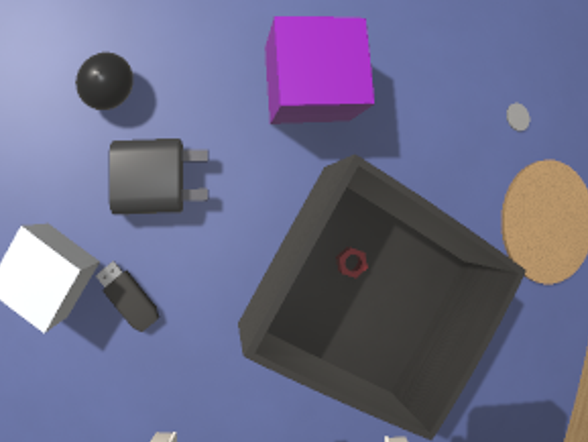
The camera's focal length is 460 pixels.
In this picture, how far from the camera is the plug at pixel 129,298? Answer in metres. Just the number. 0.251
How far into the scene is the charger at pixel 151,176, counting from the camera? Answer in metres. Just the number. 0.238
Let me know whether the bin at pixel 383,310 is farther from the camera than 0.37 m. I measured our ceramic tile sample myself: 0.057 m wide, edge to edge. no
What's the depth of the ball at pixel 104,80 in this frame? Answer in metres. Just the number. 0.224
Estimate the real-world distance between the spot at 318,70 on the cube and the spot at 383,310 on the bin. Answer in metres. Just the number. 0.151
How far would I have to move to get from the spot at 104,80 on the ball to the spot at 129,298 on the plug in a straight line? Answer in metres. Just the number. 0.123
